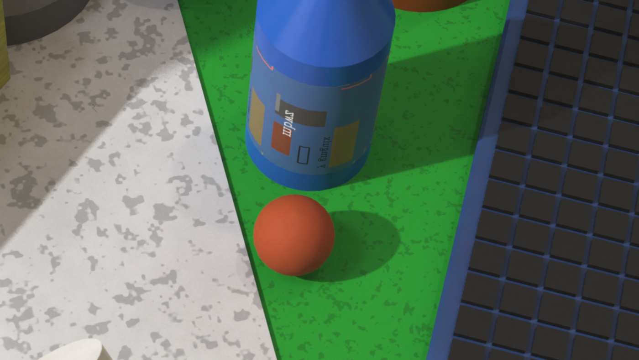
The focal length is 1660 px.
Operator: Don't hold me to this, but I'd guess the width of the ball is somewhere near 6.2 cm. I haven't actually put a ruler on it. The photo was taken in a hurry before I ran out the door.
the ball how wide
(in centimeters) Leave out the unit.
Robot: 3.9
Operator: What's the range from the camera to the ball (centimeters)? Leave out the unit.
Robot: 78.8
